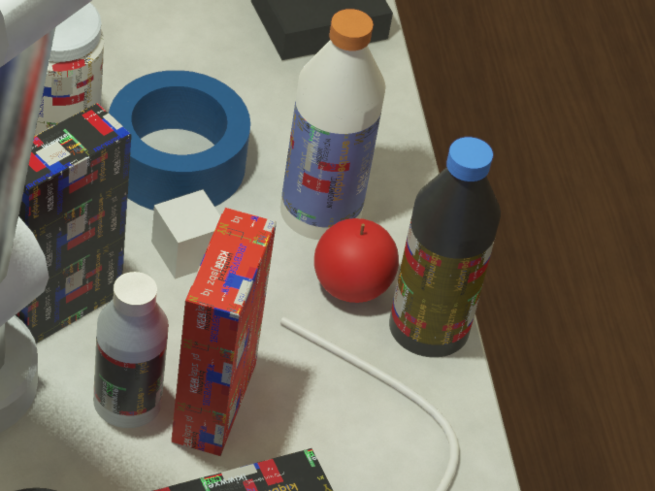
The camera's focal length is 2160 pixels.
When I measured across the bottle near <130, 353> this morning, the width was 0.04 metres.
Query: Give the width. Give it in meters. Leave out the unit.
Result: 0.04
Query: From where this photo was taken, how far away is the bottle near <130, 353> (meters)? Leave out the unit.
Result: 1.25
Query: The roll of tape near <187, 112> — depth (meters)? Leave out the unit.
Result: 1.44
